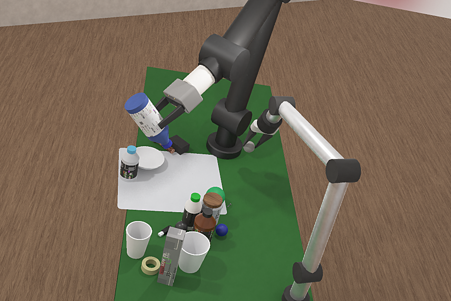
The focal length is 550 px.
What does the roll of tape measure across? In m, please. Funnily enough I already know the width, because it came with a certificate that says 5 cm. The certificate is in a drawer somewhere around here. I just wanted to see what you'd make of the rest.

You said it's 0.05 m.

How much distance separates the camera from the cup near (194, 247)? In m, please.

The depth is 1.58 m.

